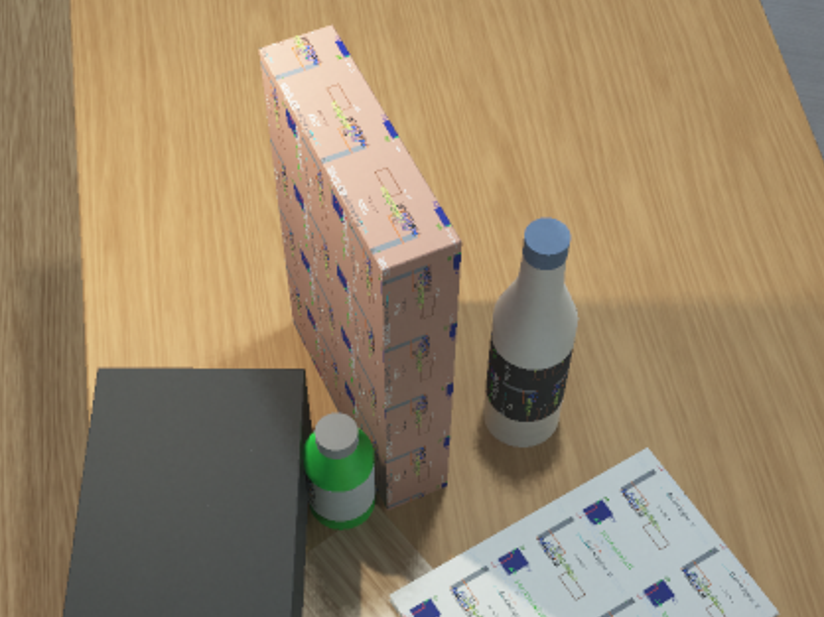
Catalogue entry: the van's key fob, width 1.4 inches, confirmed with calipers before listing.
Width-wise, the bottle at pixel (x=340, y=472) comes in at 1.9 inches.
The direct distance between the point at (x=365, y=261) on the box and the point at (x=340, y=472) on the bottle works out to 8.3 inches.
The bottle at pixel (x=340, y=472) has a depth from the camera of 38.1 inches.
